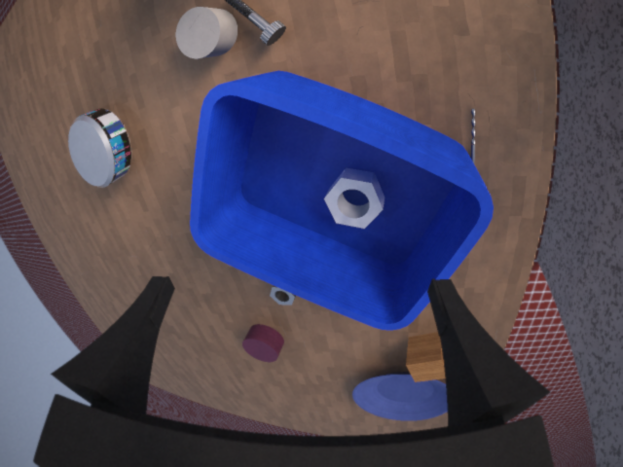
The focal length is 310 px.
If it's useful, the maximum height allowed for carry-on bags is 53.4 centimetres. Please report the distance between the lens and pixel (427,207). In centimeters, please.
23 centimeters.

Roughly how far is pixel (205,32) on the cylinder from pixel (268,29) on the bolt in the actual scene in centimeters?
4.6 centimeters.

